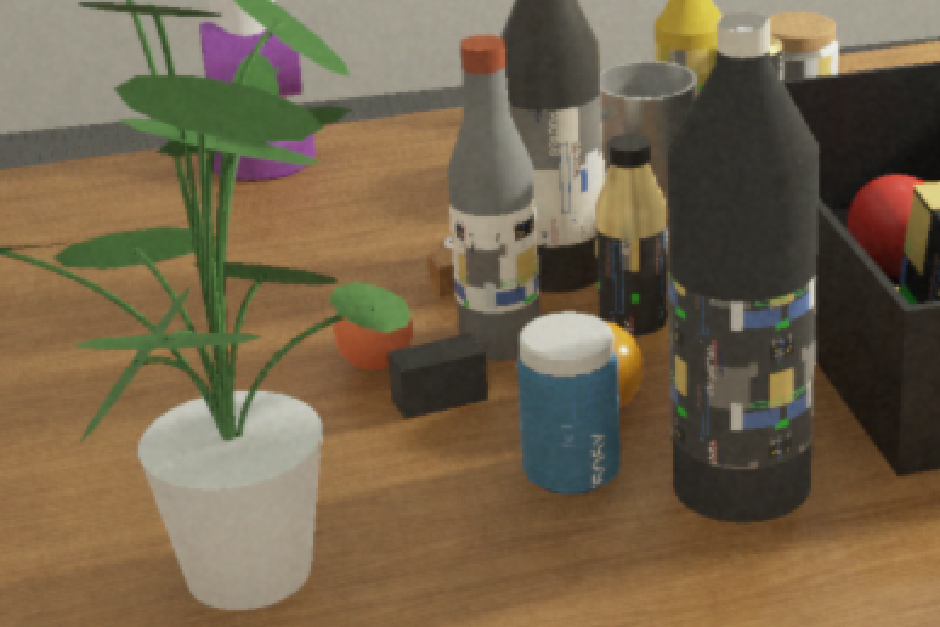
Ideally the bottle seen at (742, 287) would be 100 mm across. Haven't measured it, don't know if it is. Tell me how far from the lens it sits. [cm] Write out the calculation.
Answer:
Physical size: about 8.4 cm
Opposite edges: (671, 267), (814, 267)
Size in the image = 814 - 671 = 143 px
Focal length: about 1900 px
Distance = focal length * physical size / size in the image = 1900 * 8.4 / 143 = 111.6 cm
